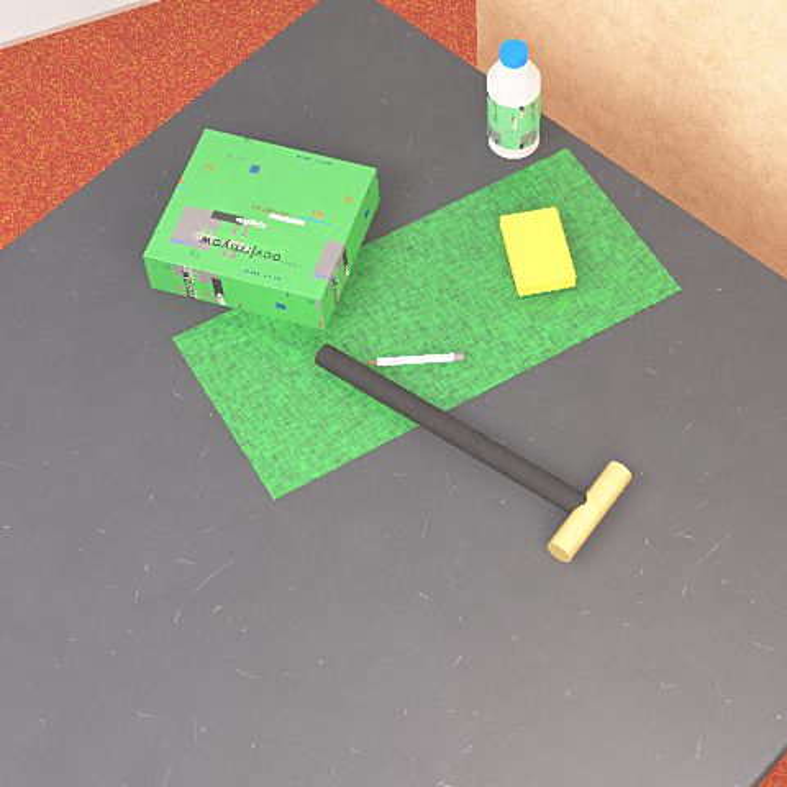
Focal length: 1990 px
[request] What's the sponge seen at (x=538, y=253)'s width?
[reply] approximately 0.06 meters
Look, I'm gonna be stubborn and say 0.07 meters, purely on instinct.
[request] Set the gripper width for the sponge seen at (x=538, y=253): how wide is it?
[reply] approximately 0.06 meters
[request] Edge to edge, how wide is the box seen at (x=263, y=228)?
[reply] approximately 0.2 meters
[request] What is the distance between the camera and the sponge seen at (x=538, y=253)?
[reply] approximately 2.09 meters
